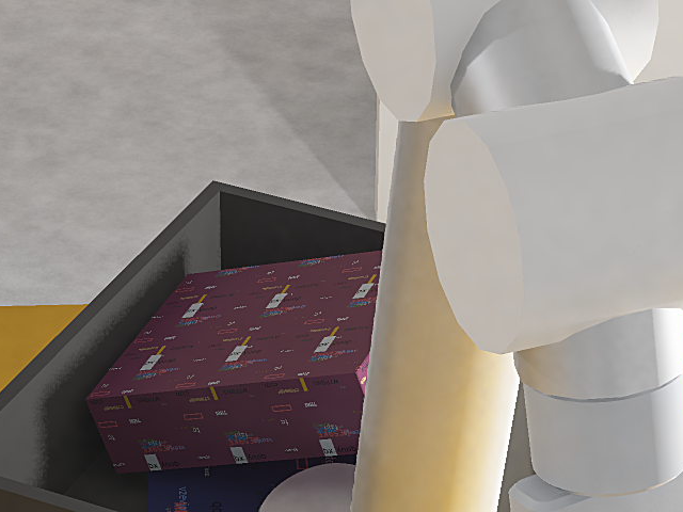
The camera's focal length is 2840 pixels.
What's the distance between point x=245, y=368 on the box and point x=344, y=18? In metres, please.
2.424 meters
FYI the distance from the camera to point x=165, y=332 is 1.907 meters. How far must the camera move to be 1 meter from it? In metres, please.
0.907 meters
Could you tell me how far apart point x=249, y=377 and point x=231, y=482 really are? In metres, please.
0.098 meters
